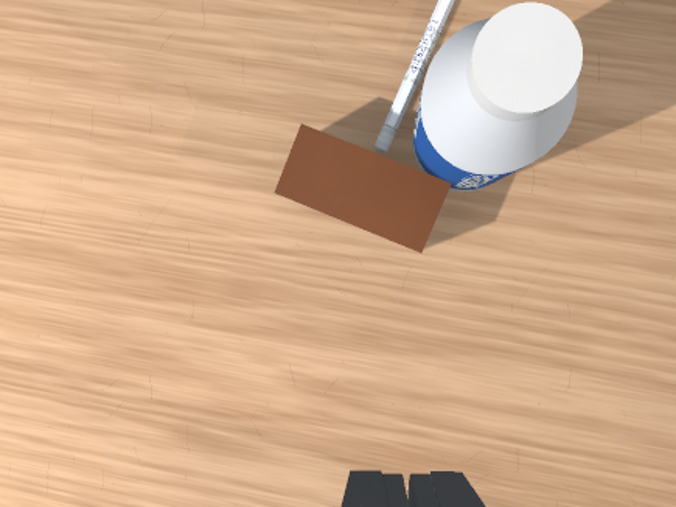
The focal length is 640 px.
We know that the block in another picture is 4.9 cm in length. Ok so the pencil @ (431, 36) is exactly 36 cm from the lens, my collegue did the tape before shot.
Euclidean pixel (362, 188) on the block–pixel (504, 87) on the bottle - 13.6 cm
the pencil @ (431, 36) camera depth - 36 cm
